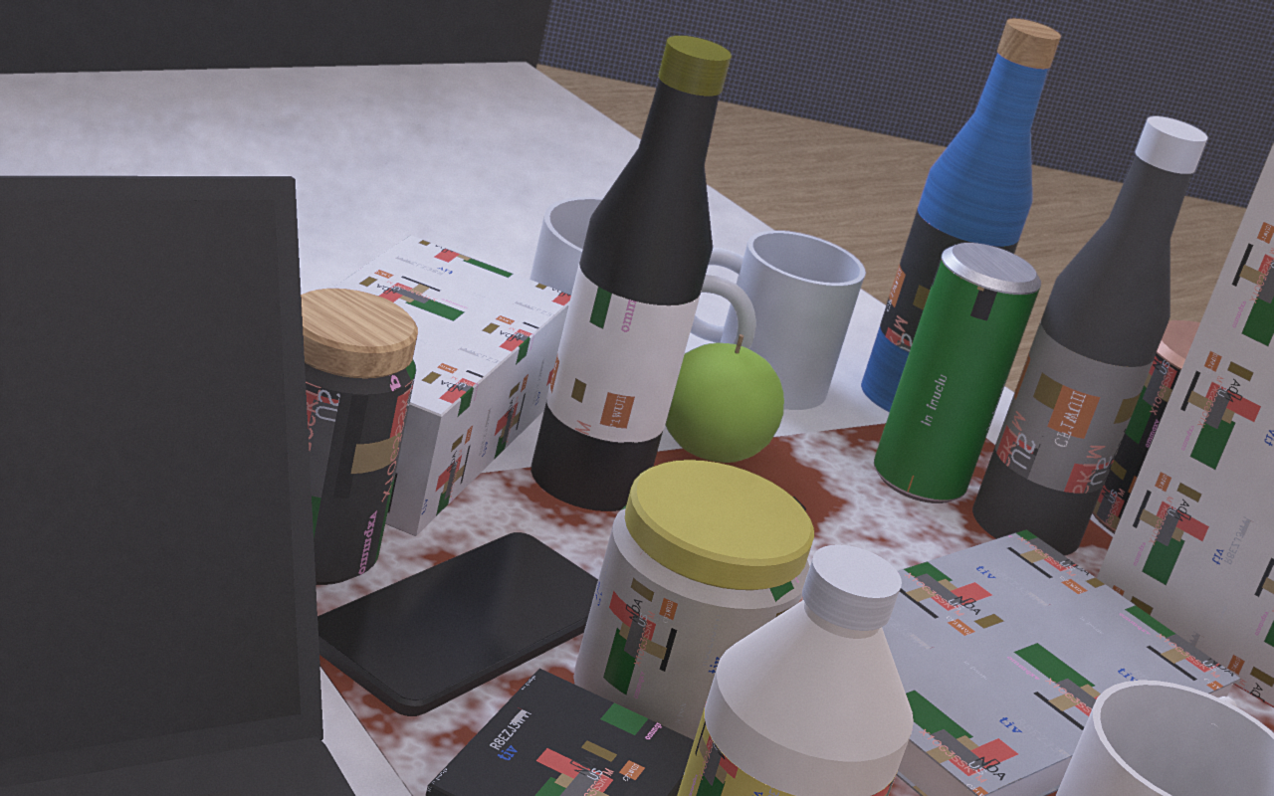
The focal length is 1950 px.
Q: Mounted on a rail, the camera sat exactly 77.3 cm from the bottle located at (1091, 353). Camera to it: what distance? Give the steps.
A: Distance from the camera = 77.3 cm (given)
No estimate is needed, so the answer is 77.3 cm.
